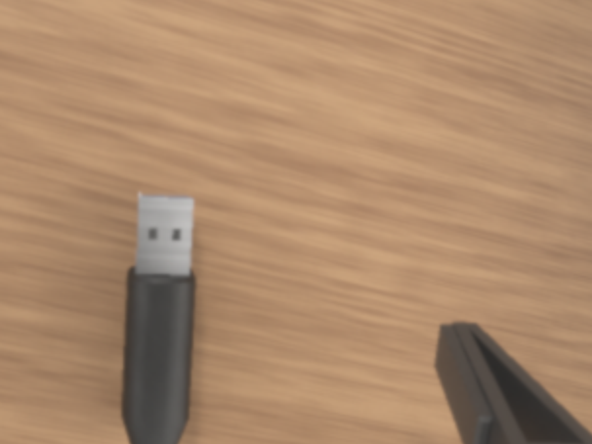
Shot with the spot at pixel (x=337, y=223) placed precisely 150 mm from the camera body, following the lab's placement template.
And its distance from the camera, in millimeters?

150

